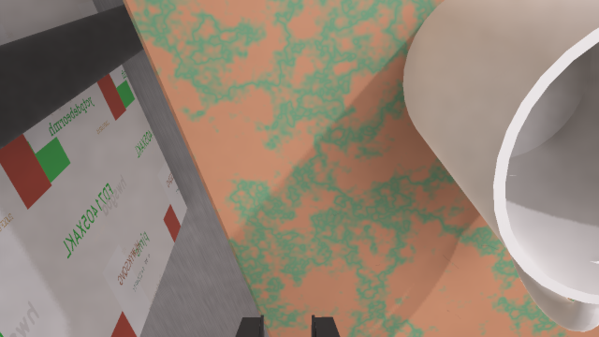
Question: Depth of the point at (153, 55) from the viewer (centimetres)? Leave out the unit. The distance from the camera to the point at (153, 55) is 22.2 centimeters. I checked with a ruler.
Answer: 22.2

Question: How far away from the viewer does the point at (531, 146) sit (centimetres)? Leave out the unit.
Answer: 23.9

